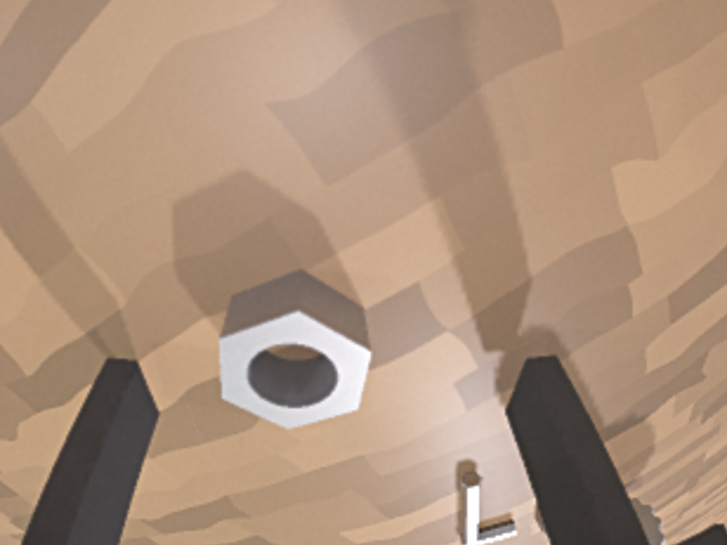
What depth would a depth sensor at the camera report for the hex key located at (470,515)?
roughly 4.9 inches
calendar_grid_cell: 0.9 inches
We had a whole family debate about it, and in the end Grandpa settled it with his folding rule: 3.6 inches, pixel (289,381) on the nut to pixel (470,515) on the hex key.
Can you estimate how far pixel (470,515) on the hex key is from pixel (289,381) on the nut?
3.6 inches
